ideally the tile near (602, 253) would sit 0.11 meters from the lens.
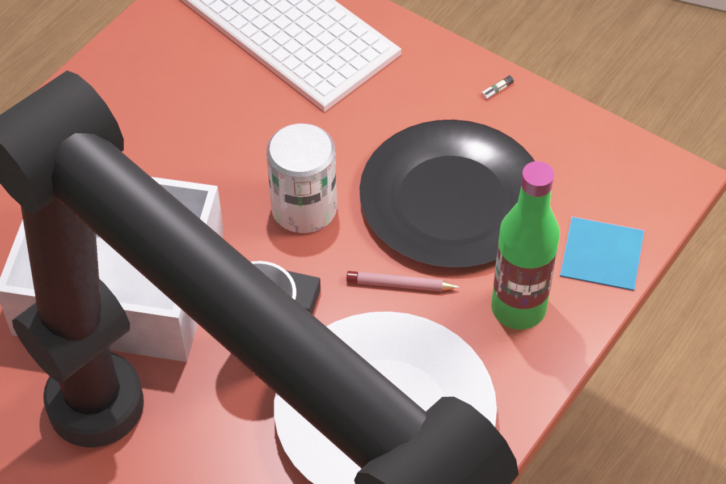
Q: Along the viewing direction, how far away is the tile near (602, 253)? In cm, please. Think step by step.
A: Real size ≈ 8.1 cm
Opposite edges: (566, 246), (639, 260)
Size in the image = √((639 - 566)² + (260 - 246)²) = 74 px
Focal length ≈ 1490 px
Distance = focal length × real size / size in the image = 1490 × 8.1 / 74 = 163.1 cm
